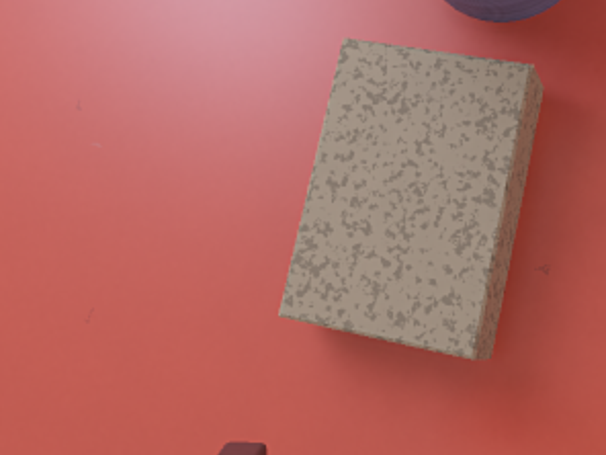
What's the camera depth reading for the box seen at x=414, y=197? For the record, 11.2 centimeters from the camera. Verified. 11.2 centimeters.
